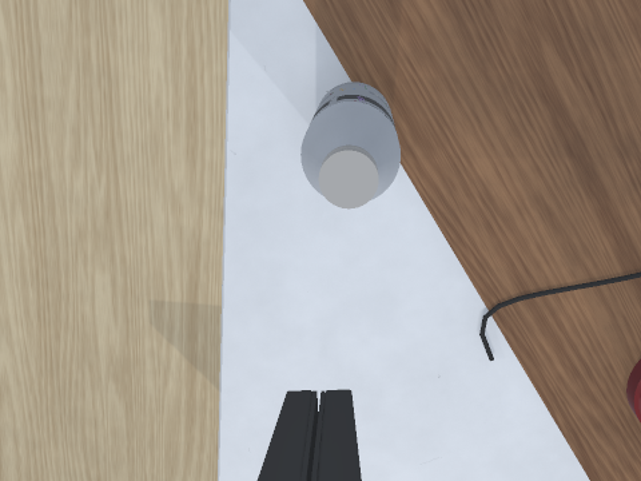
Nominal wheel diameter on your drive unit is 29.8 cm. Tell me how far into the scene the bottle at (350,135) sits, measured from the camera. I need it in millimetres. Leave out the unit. 348
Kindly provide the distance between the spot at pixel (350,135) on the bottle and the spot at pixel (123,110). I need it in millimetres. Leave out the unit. 1131
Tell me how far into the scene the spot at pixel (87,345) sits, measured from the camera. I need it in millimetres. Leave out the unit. 1567
